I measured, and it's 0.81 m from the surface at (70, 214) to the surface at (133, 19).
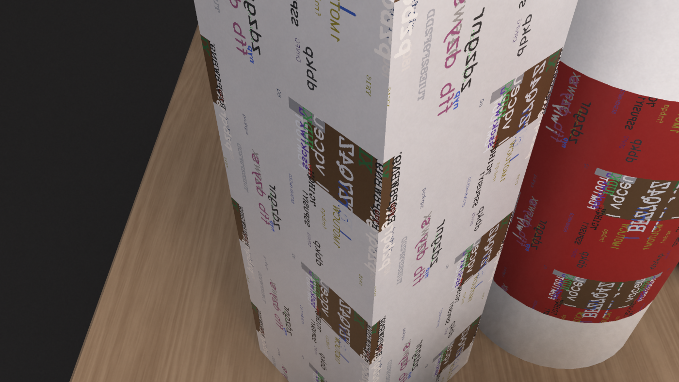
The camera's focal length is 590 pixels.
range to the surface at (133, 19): 1.81 m
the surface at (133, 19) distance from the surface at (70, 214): 0.81 m
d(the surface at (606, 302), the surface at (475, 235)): 0.09 m
